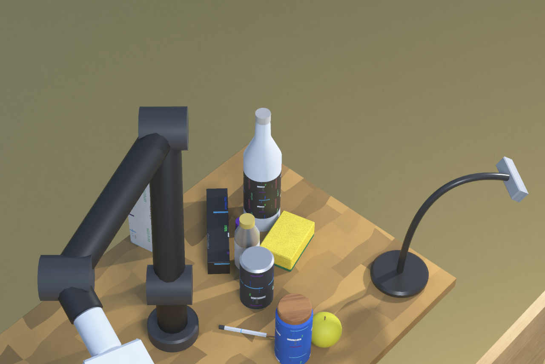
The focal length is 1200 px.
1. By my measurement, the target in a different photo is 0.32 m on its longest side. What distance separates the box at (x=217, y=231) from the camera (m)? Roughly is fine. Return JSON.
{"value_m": 2.4}
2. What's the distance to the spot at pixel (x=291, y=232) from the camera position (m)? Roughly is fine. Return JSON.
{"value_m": 2.4}
